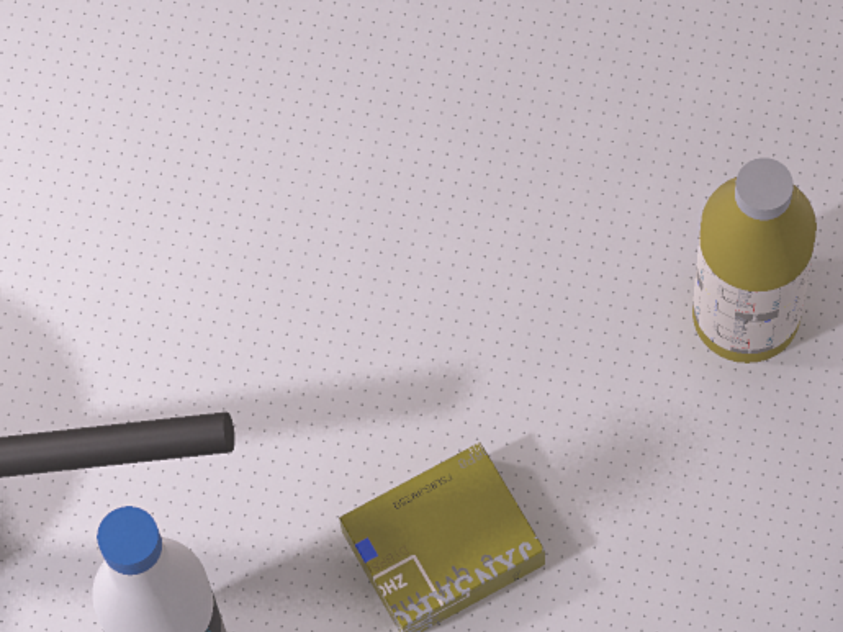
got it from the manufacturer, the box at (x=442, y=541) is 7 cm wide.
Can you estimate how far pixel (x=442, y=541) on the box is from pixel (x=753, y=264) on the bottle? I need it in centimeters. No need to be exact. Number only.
18
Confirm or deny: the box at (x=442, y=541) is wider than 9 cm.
no
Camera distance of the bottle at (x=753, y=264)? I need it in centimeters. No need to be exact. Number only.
131
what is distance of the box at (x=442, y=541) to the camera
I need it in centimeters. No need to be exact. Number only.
136
